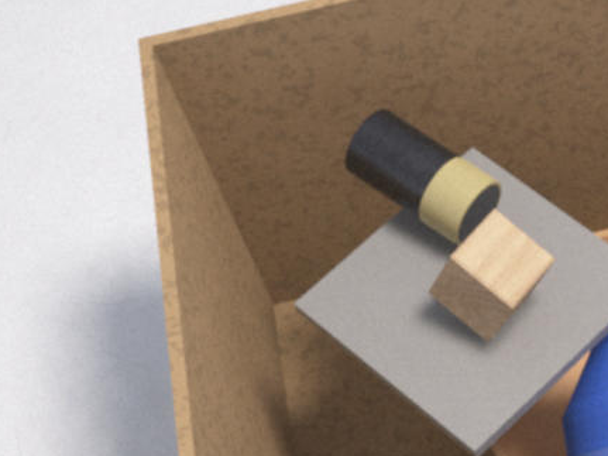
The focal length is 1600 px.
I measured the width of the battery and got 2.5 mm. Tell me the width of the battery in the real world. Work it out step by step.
2.5 mm can't be right, so I'll go by the picture.
Distance ~ 55.1 cm
Edge pixels: (401, 207), (441, 146)
Size in the image = sqrt((441 - 401)**2 + (207 - 146)**2) = 73 px
Real size = distance * size in the image / focal length = 55.1 * 73 / 1600 = 2.5 cm
